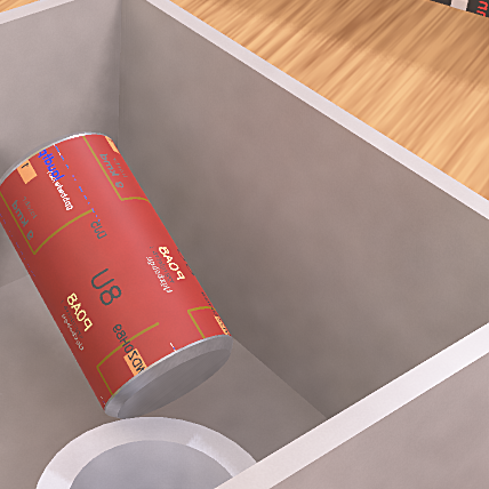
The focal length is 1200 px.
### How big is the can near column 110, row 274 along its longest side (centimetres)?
13.2

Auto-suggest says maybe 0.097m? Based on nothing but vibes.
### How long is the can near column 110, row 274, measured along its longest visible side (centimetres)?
13.2

